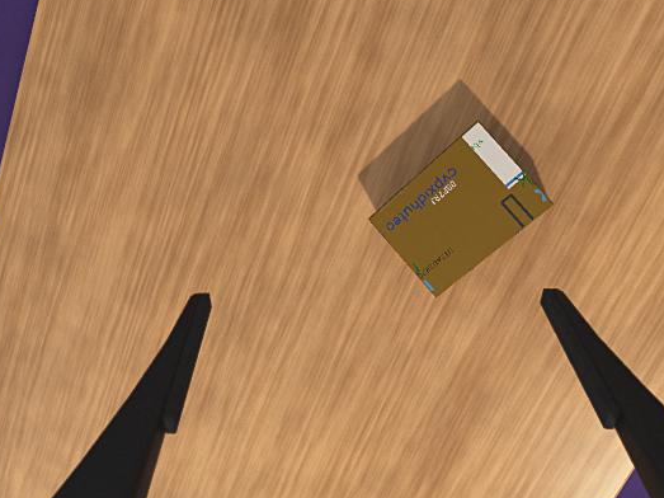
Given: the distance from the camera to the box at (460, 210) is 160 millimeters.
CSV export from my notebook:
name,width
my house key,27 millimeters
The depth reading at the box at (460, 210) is 160 millimeters.
